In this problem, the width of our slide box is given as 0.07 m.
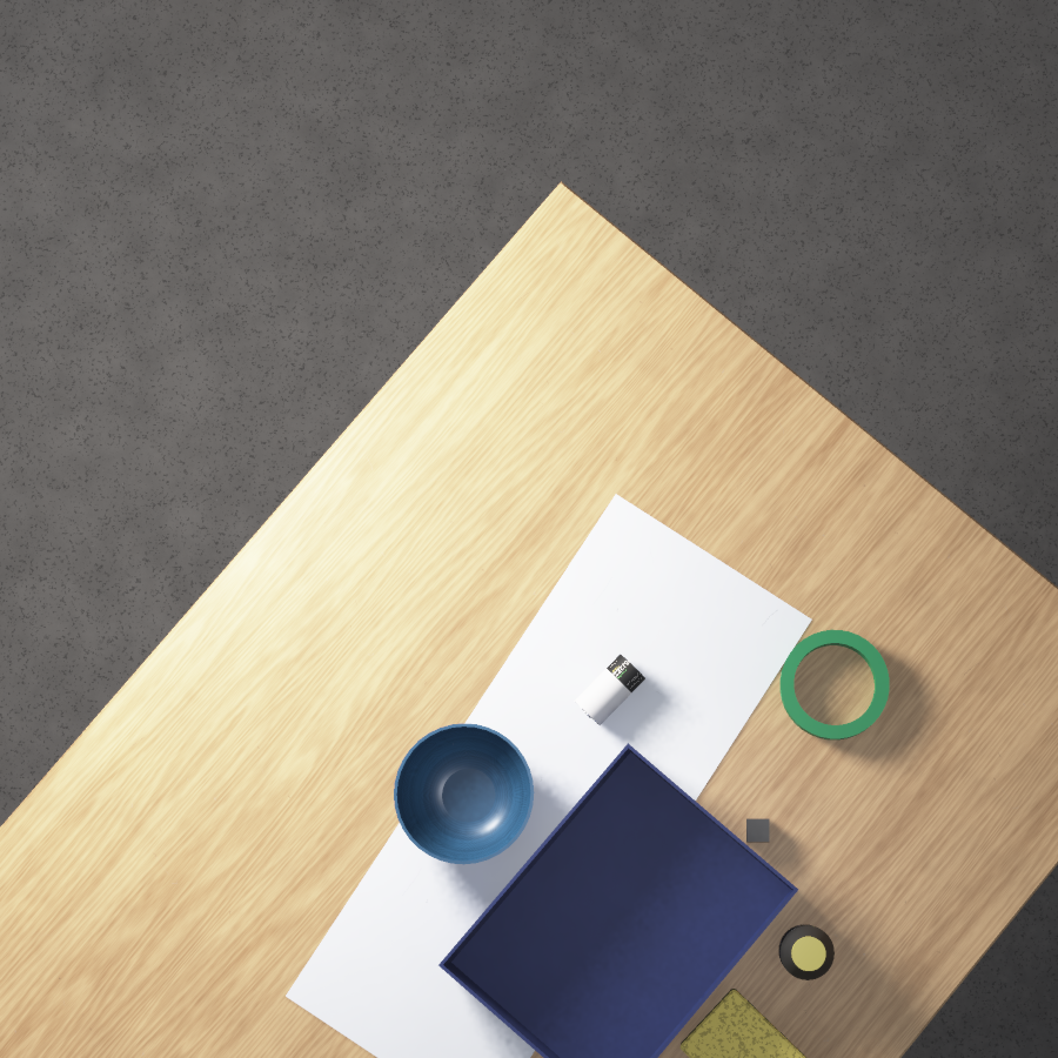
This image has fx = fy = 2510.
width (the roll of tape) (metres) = 0.1
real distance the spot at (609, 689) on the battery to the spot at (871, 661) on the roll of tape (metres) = 0.24
